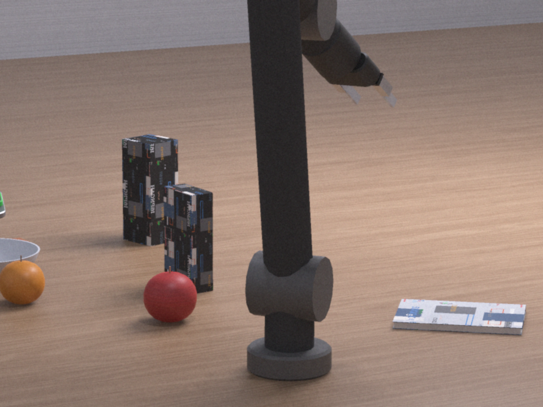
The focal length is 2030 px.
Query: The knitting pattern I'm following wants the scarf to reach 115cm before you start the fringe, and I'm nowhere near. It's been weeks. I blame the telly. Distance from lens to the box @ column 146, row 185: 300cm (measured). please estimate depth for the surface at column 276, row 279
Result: about 236cm
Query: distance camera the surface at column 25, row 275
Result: about 267cm
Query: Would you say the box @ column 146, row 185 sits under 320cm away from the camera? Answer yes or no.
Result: yes
